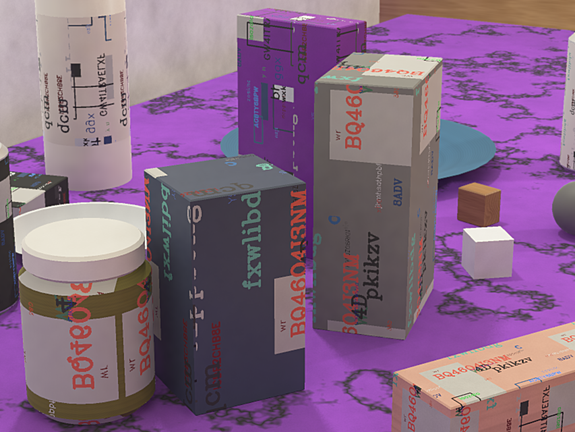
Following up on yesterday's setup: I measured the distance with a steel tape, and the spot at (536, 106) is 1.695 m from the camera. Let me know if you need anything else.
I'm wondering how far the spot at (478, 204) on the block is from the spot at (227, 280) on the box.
Approx. 0.448 m
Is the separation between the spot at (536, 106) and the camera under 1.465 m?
No
